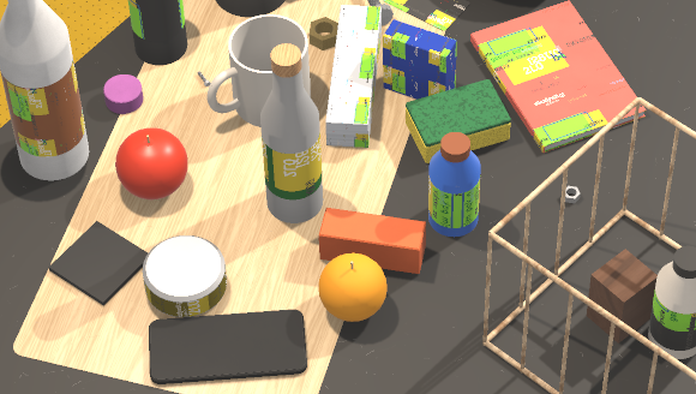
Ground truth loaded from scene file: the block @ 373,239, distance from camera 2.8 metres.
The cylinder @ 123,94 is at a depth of 3.01 metres.
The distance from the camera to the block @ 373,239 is 2.8 metres.
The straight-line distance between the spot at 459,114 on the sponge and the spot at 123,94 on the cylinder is 0.48 metres.
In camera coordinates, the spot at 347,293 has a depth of 2.73 metres.
